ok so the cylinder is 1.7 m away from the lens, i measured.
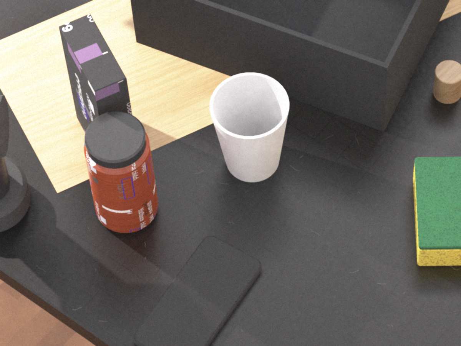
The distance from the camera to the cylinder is 1.7 m.
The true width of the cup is 0.06 m.
